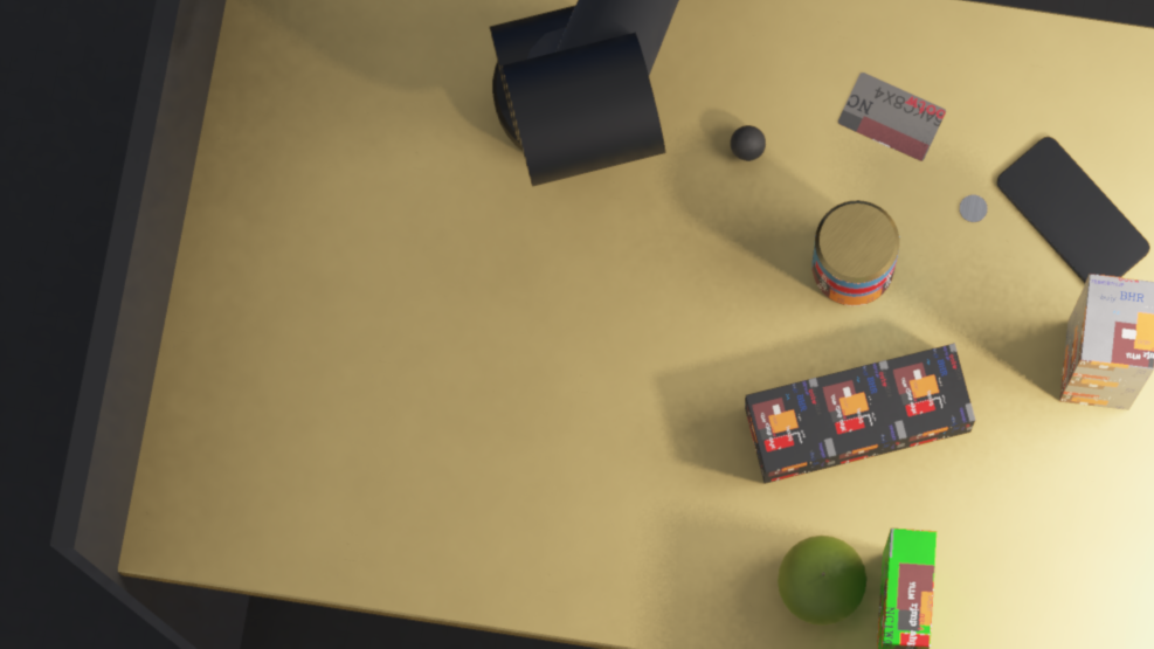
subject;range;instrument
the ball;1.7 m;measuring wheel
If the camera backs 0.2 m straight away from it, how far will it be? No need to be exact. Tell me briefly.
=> That comes to 1.9 m.
